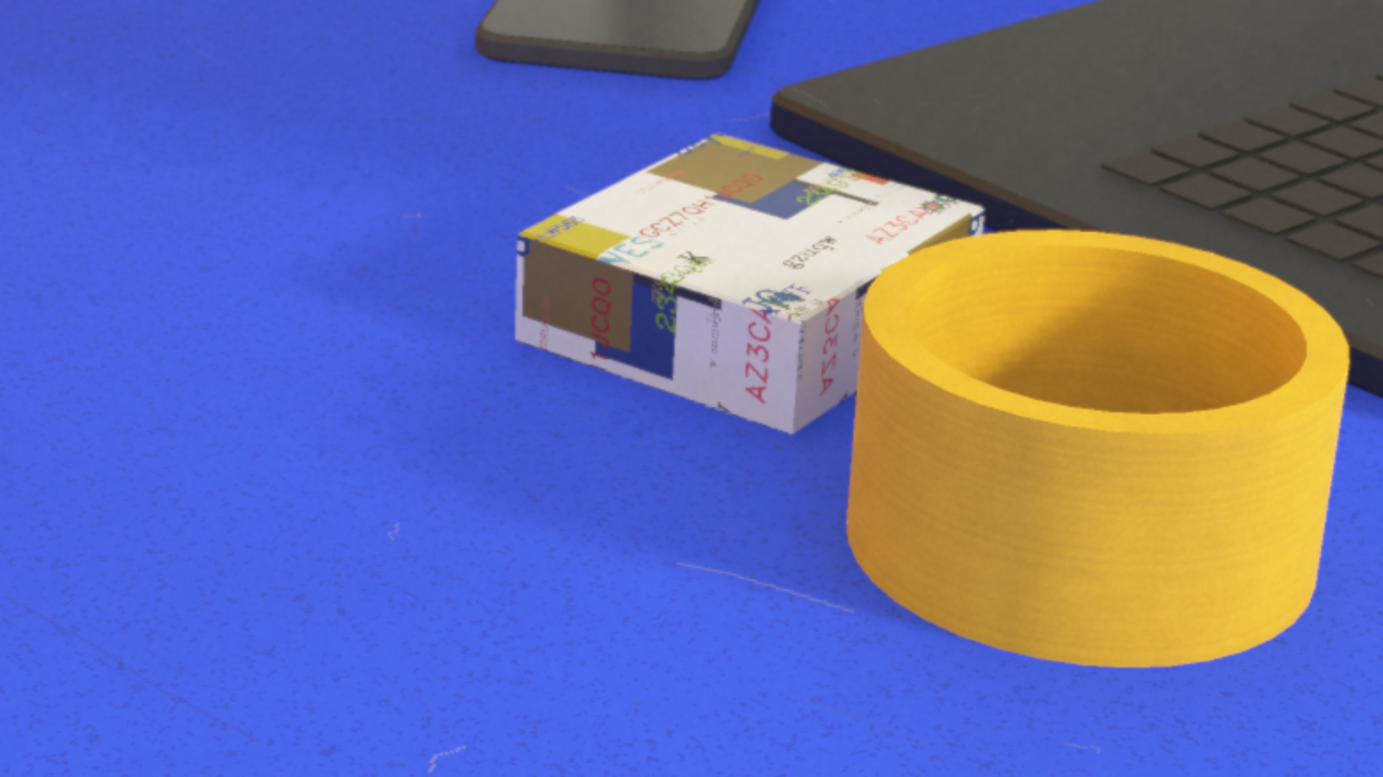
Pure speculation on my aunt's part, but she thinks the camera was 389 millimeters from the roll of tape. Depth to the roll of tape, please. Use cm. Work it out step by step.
Actual span ≈ 8.9 cm
Opposite edges: (855, 414), (1330, 482)
Span in pixels = √((1330 − 855)² + (482 − 414)²) = 480 px
Focal length ≈ 2880 px
Distance = focal length × actual span / span in pixels = 2880 × 8.9 / 480 = 53.4 cm
